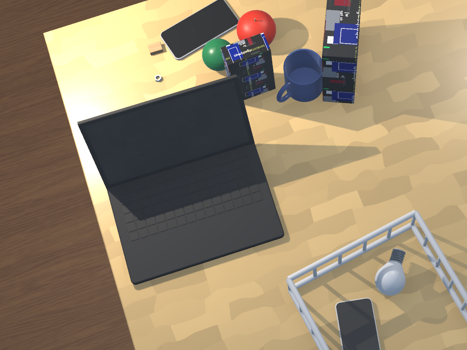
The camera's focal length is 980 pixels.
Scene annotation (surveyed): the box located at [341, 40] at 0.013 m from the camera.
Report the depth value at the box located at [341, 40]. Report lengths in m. It looks closer to 1.82 m, so I'd double-check that 0.013 m.
